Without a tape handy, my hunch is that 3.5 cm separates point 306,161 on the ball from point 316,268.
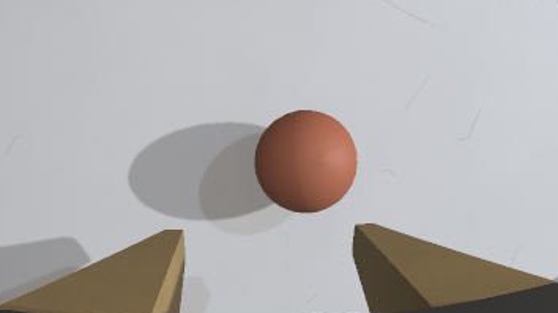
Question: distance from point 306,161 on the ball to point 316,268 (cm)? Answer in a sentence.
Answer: Taking depth into account, point 306,161 on the ball and point 316,268 are 6.3 cm apart.

